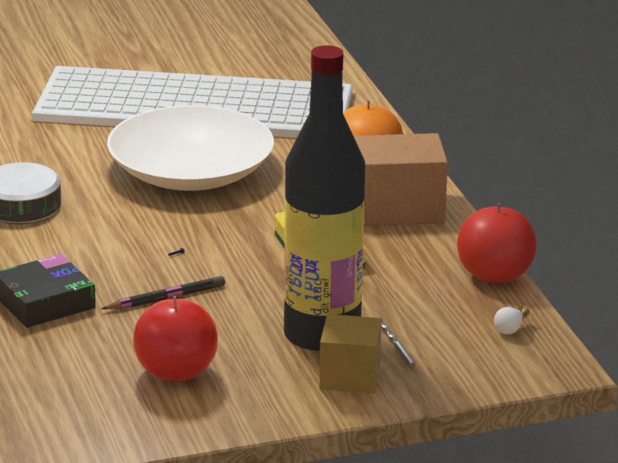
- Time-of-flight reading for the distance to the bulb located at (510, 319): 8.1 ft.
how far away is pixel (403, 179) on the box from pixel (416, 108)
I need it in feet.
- roughly 6.9 ft
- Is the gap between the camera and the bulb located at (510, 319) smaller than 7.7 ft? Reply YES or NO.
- NO
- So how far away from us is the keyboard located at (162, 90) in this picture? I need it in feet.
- roughly 9.7 ft
